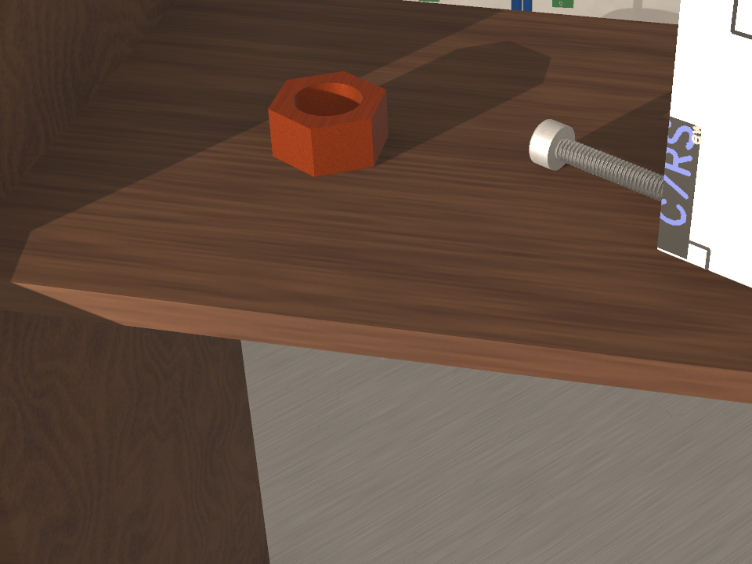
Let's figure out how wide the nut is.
28 mm
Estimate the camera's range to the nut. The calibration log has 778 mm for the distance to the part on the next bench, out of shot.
325 mm
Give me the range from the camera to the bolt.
329 mm
